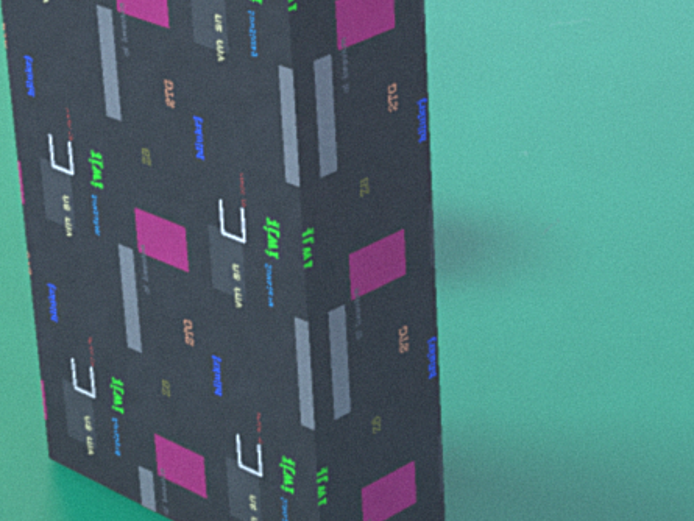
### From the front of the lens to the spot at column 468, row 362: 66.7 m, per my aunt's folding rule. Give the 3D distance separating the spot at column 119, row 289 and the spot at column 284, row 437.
5.1 cm

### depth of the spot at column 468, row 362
That 66.7 m doesn't fit this picture. I'd estimate 66.7 cm.

